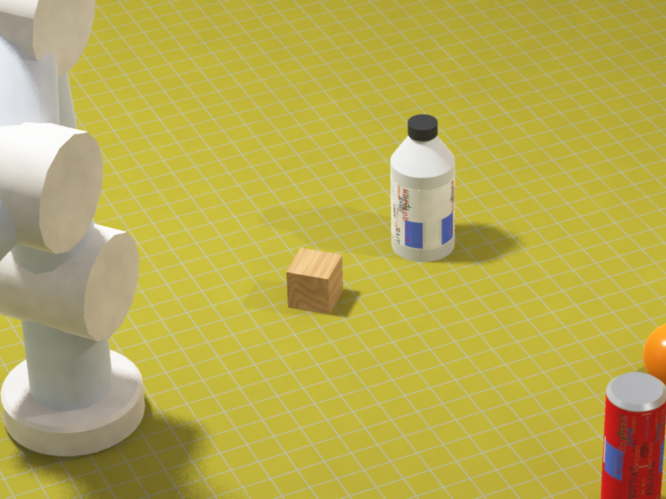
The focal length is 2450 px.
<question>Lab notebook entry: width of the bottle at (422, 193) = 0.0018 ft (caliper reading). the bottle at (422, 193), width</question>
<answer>I think there's been a mix-up: it looks like 0.2 ft, not 0.0018 ft.</answer>
